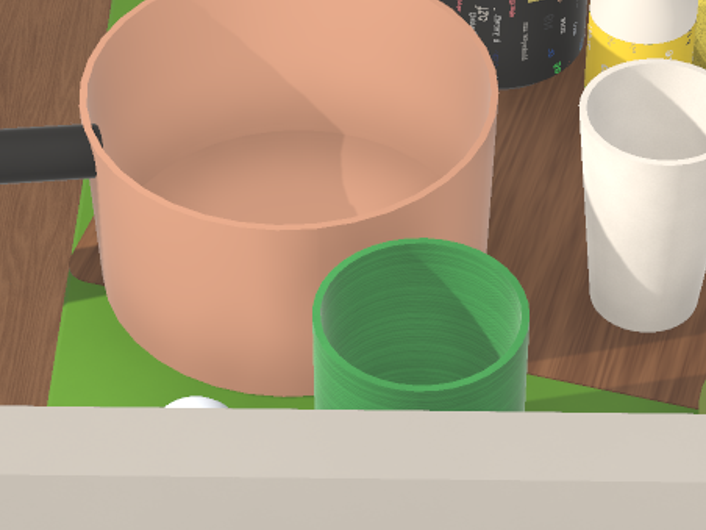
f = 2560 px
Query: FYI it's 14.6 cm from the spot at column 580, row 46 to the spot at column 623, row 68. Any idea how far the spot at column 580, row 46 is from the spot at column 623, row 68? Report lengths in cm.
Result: 14.6
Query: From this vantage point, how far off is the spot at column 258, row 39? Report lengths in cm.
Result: 103.3
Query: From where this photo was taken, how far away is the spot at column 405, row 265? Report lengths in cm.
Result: 89.6
